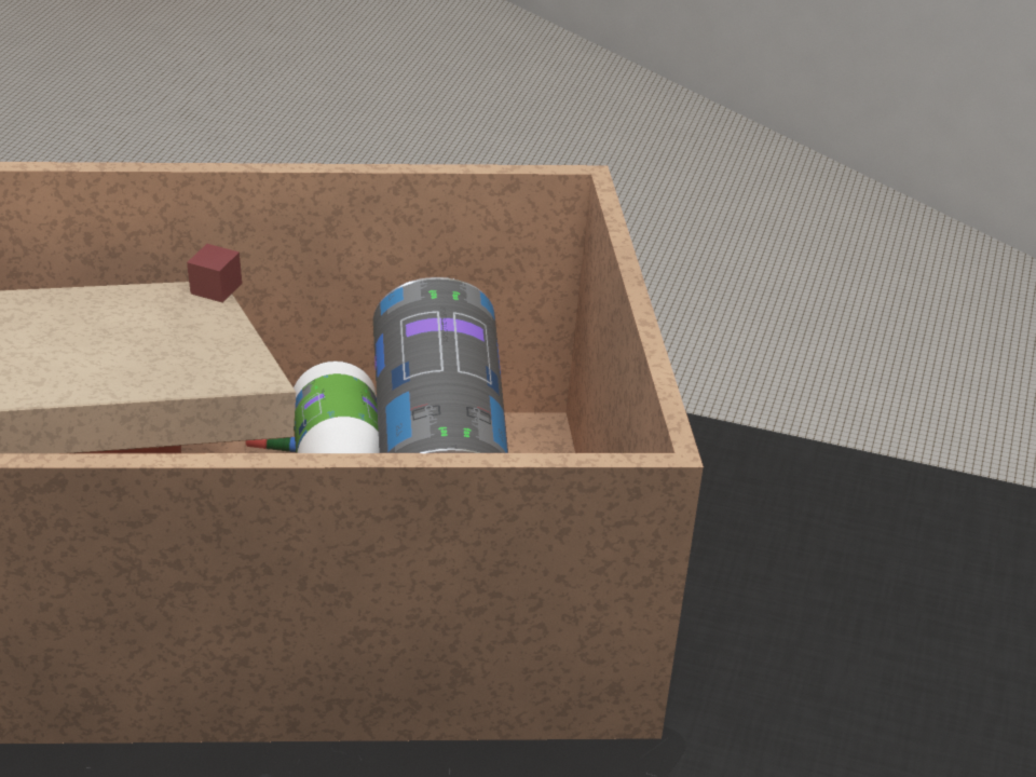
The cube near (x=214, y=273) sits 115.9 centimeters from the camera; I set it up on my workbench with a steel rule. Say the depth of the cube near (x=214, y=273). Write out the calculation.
Distance from the camera ≈ 115.9 cm, as given
No estimate is needed, so the answer is 115.9 cm.
